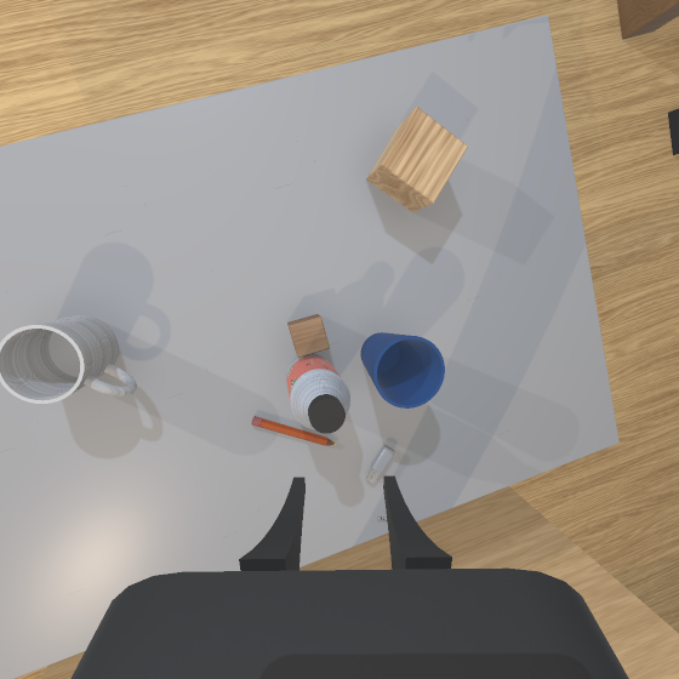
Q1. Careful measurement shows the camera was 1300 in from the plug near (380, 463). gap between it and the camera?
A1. 1300 in can't be right. It looks like about 19.2 in.

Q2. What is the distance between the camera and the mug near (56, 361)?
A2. 16.4 in

